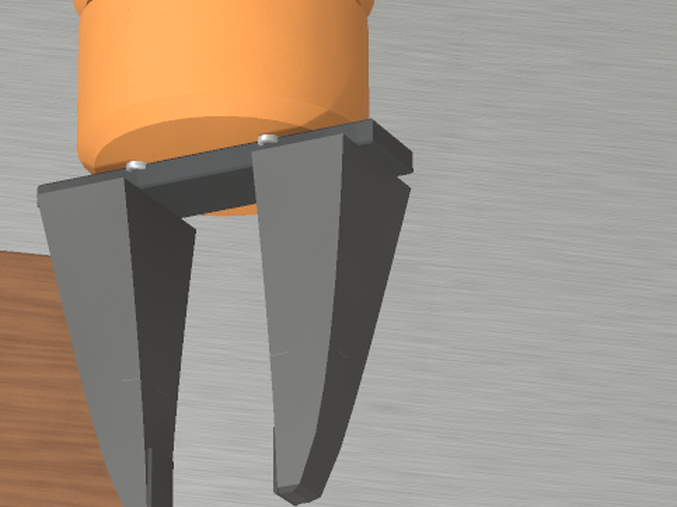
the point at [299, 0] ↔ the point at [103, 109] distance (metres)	0.051
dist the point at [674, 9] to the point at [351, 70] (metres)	1.211
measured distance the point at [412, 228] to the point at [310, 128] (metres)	1.139
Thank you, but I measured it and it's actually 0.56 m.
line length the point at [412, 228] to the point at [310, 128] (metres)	0.56
